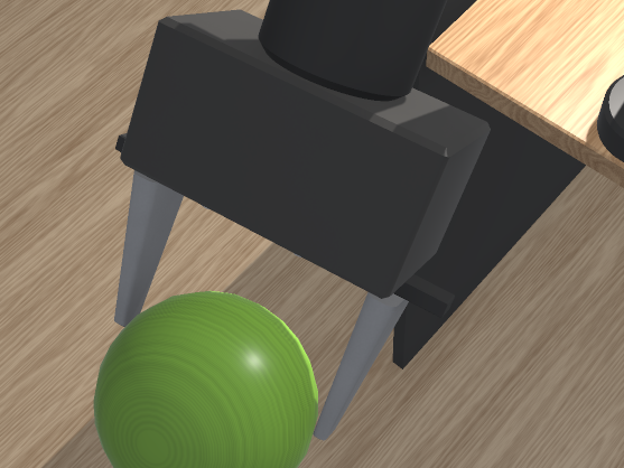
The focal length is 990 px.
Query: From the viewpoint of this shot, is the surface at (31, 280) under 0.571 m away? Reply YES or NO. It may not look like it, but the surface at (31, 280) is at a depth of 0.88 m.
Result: NO
